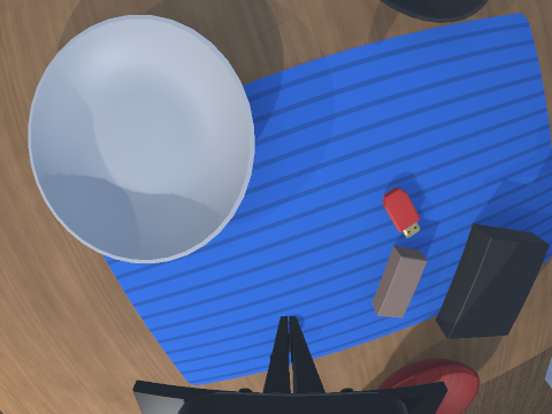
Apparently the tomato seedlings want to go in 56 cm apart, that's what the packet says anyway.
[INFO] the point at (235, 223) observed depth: 25.1 cm
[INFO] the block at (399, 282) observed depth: 24.7 cm
